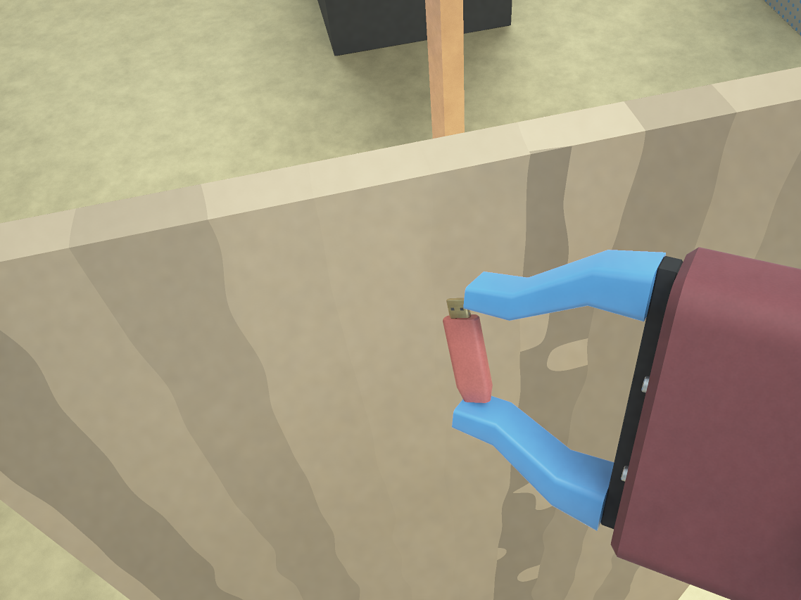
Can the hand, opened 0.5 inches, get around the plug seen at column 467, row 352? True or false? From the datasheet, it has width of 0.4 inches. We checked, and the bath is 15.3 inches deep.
True

